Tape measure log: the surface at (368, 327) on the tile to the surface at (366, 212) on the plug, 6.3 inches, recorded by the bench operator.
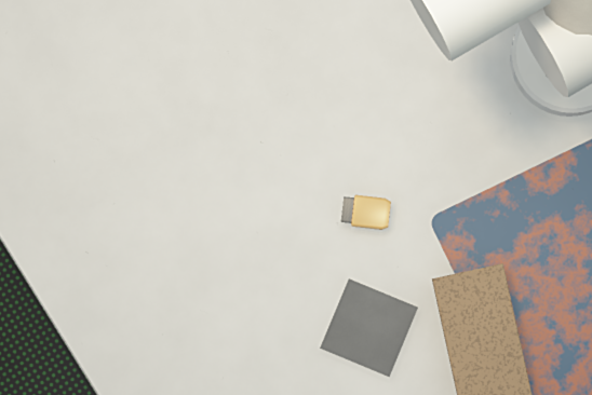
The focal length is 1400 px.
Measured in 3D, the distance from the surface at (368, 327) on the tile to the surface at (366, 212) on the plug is 6.3 inches.
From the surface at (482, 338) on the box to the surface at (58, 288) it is 23.3 inches.
